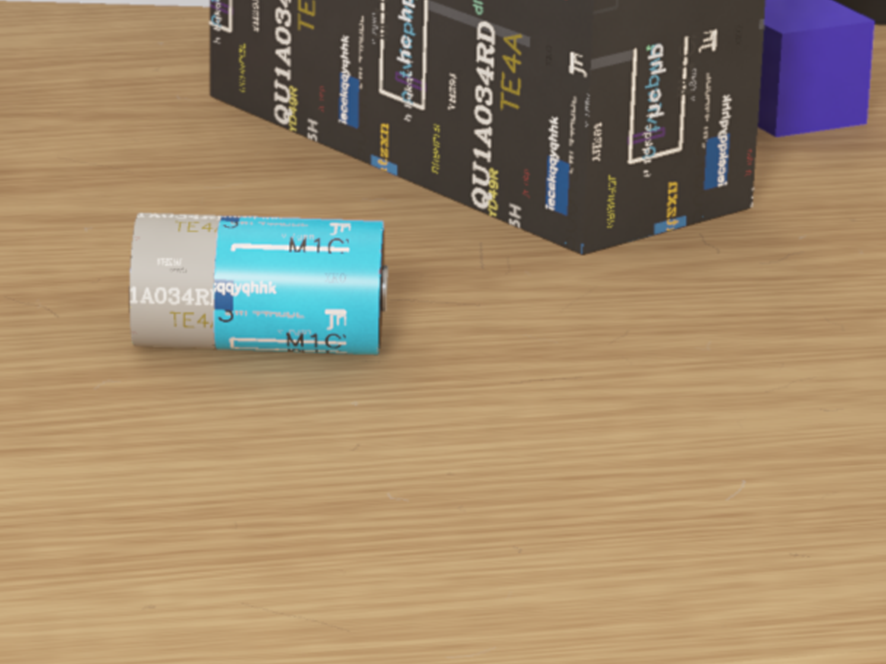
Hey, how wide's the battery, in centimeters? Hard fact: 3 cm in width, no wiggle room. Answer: 3 cm wide.
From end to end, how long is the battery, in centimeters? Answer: It's 5.9 cm long.
